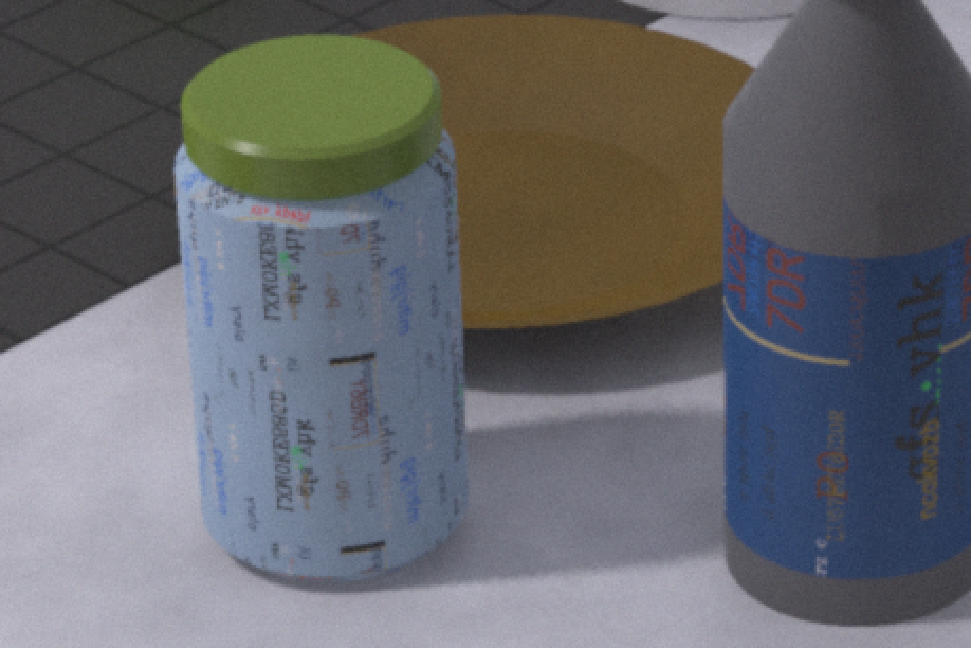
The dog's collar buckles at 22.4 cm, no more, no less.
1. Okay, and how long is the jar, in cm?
Roughly 14.3 cm at its longest.
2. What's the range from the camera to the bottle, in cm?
Its depth is about 105.3 cm.
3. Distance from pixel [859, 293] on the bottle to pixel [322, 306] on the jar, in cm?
Roughly 13.7 cm.
